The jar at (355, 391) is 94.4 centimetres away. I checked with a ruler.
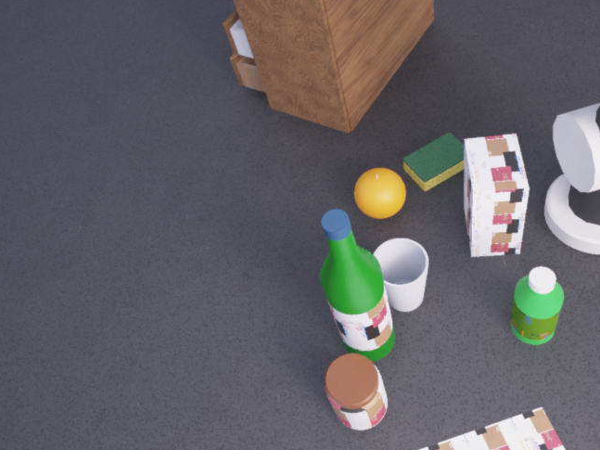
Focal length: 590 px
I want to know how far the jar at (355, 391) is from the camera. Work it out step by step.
Depth = 94.4 cm (given)
No estimate is needed, so the answer is 94.4 cm.
